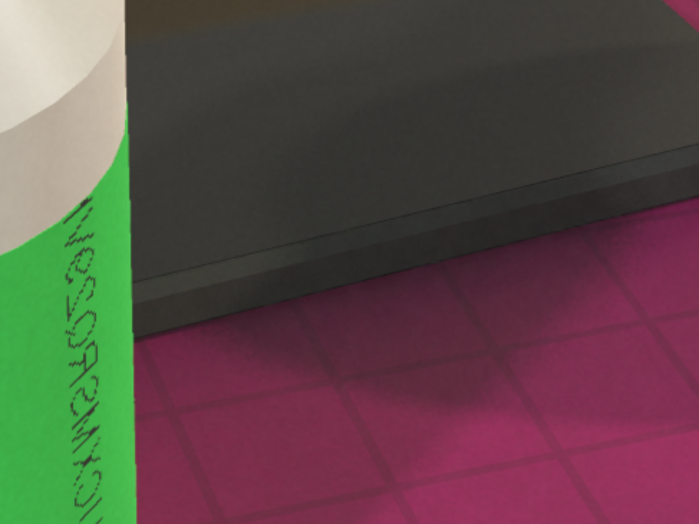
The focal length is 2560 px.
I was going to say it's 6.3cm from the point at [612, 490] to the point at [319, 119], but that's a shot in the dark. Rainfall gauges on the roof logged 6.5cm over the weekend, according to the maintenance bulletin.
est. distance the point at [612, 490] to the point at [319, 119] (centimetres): 7.2
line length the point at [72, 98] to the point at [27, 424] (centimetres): 3
